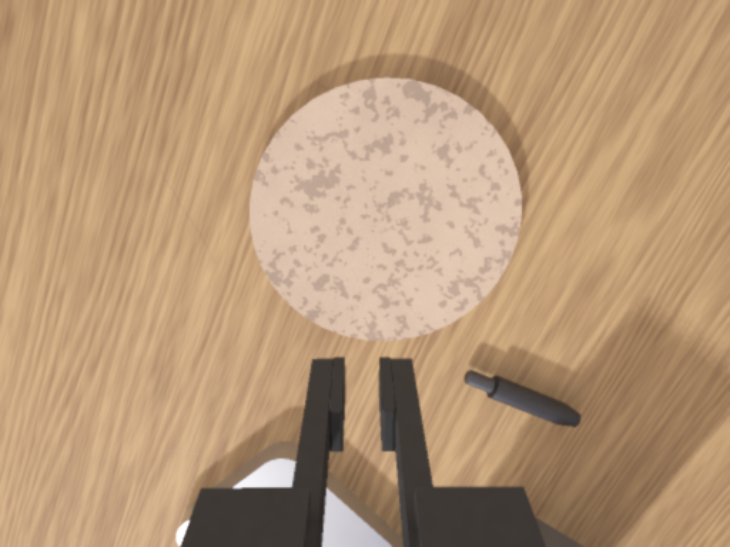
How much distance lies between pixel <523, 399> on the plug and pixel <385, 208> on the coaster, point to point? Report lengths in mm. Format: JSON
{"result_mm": 87}
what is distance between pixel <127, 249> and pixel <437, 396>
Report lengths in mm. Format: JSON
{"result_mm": 122}
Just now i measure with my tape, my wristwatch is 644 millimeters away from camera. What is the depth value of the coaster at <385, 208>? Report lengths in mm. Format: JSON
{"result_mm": 194}
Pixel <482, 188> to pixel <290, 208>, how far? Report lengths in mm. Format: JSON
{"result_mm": 62}
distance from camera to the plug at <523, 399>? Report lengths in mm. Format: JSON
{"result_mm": 217}
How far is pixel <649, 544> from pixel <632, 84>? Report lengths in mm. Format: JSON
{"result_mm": 192}
